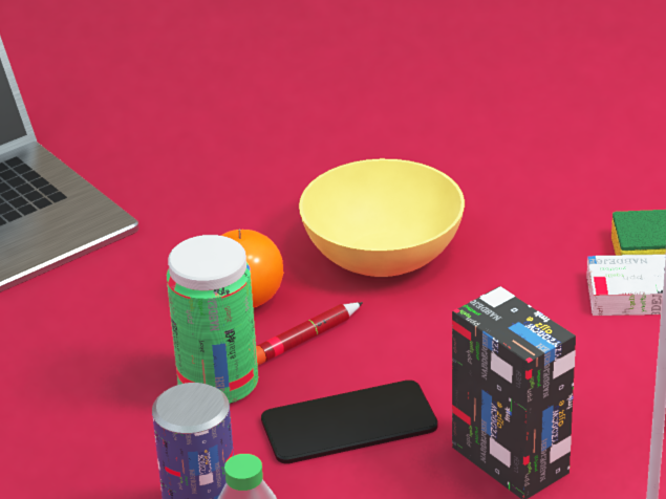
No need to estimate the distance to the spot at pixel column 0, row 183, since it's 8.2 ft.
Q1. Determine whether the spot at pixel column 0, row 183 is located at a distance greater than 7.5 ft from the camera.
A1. yes

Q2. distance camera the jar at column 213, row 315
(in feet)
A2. Depth: 6.7 ft.

